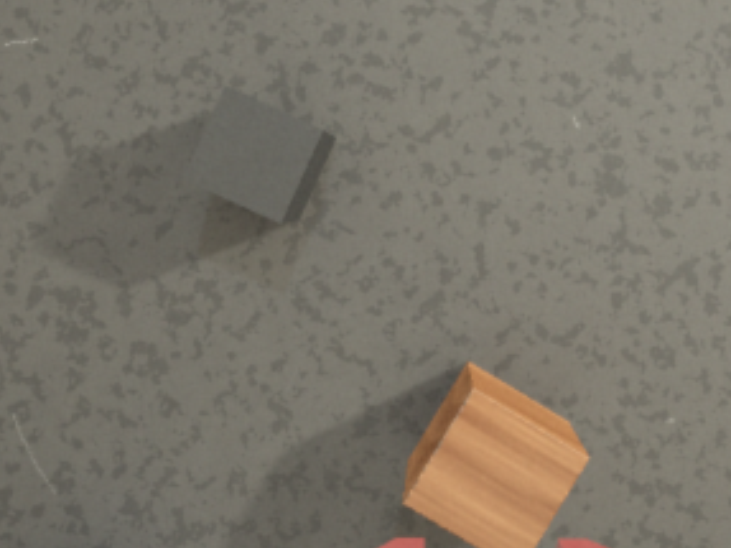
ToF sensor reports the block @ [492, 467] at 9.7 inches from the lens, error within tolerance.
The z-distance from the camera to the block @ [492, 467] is 9.7 inches.
